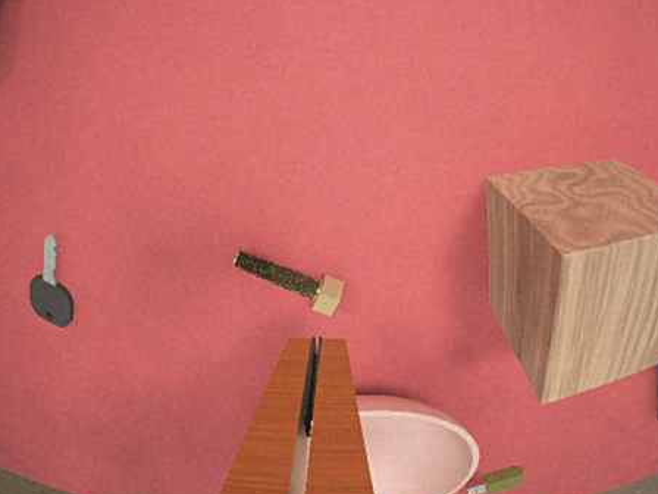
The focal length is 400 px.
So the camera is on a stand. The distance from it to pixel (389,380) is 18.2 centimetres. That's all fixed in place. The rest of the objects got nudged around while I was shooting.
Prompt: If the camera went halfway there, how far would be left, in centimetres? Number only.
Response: 9.1

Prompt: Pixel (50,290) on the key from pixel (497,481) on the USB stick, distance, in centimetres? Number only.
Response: 29.1

